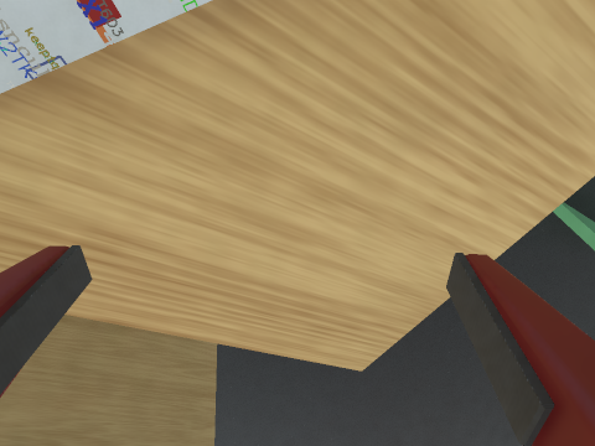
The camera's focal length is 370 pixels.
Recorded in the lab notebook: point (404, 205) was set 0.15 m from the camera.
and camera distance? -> 0.15 m
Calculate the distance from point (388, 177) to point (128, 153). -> 0.091 m
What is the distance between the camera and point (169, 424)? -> 0.4 m
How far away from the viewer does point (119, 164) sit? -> 0.121 m
